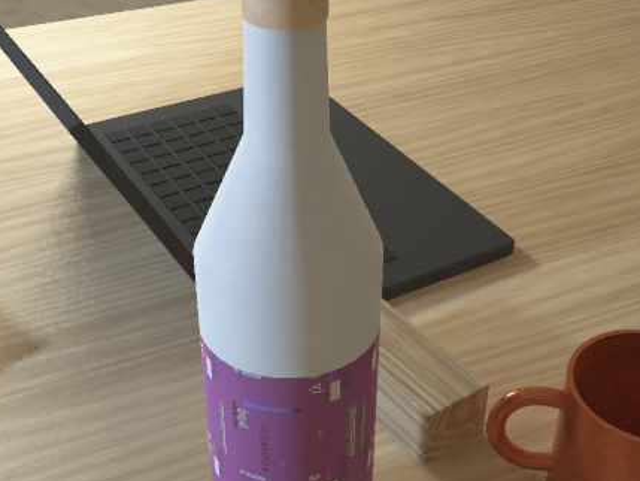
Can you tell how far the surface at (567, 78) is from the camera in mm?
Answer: 978
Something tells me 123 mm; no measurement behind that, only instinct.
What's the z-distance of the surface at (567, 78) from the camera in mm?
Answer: 978
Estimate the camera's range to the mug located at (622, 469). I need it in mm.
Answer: 486
